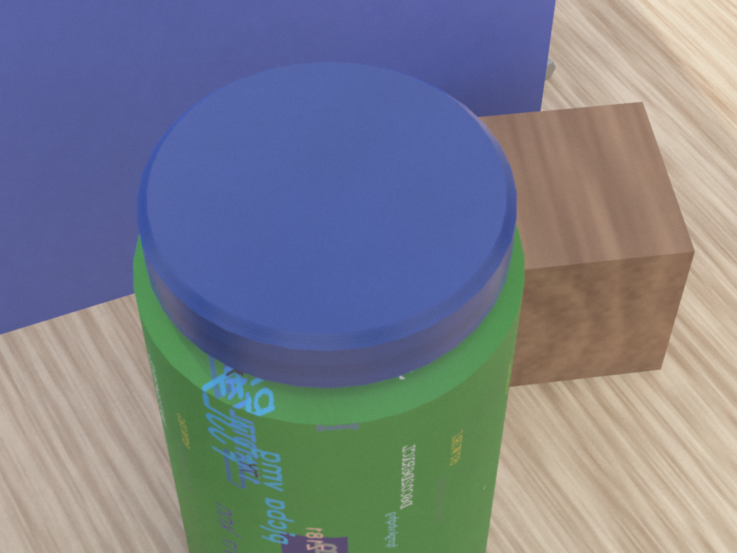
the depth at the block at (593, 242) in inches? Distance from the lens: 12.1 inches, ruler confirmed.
12.1 inches

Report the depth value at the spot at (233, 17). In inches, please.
Roughly 11.8 inches

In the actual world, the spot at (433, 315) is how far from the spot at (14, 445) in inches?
Roughly 6.4 inches

